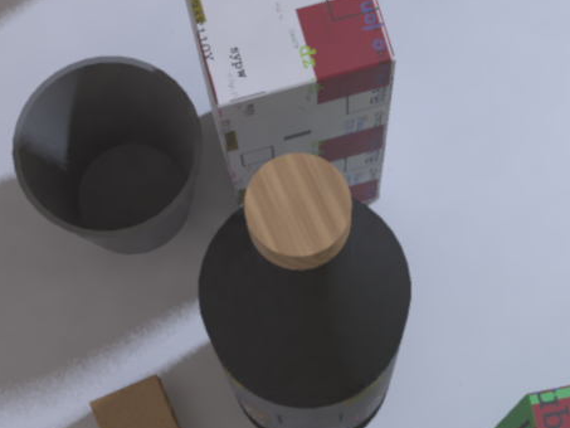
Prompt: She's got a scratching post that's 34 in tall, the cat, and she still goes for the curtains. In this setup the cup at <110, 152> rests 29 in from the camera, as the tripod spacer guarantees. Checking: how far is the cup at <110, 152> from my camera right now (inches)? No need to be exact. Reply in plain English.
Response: The camera is separated from the cup at <110, 152> by 29 in.

